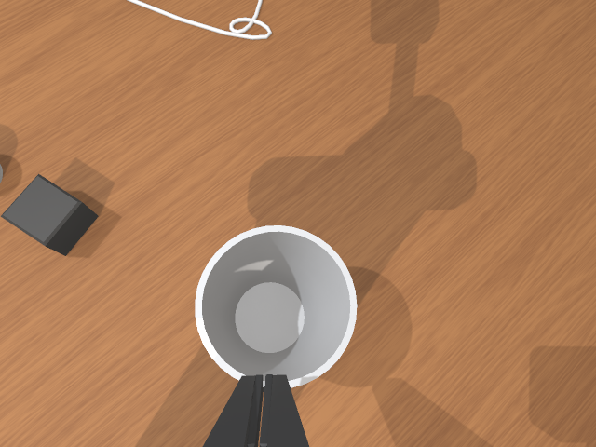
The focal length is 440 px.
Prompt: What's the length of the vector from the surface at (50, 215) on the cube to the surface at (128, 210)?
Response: Roughly 4.9 cm

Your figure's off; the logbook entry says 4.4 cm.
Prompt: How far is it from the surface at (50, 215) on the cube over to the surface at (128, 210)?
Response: 4.4 cm

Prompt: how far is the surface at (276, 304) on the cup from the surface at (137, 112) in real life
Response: Roughly 15.2 cm

